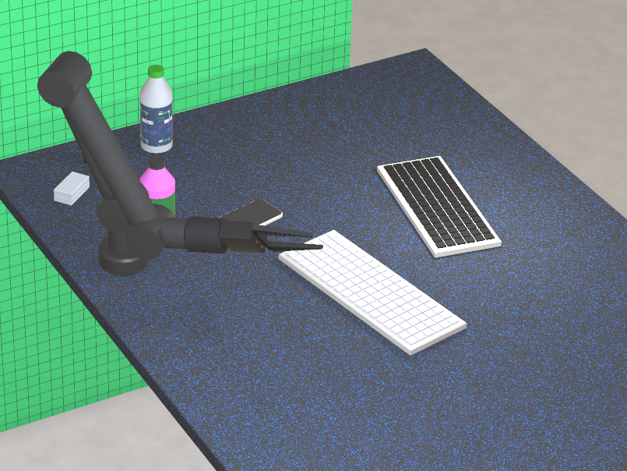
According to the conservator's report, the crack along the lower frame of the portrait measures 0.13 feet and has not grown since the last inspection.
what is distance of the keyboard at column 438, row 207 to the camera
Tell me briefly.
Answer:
That's 14 feet.
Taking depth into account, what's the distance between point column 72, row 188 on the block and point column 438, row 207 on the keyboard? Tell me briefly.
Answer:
About 2 feet apart.
